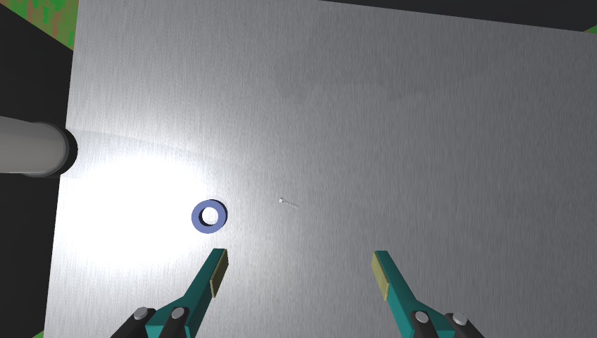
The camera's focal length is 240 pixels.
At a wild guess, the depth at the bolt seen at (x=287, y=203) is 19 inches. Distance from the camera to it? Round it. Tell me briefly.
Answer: Depth: 17 inches.
